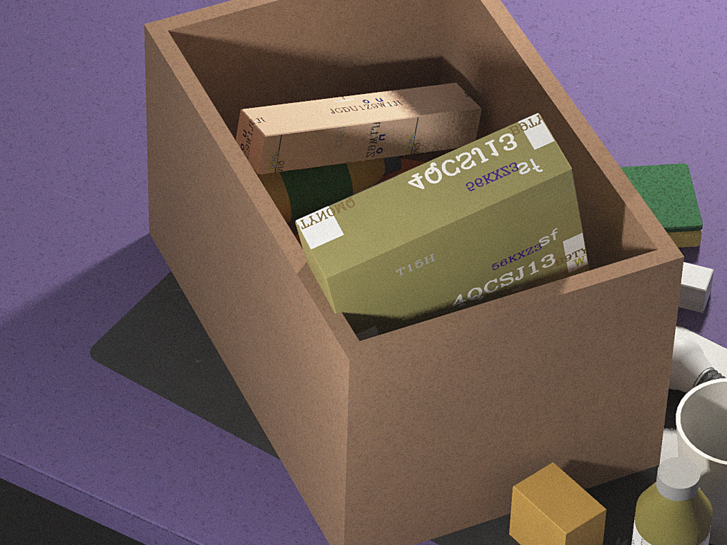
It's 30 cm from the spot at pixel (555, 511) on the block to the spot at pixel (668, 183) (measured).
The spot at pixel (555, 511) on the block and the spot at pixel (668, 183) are 30 cm apart.
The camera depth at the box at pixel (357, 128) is 215 cm.
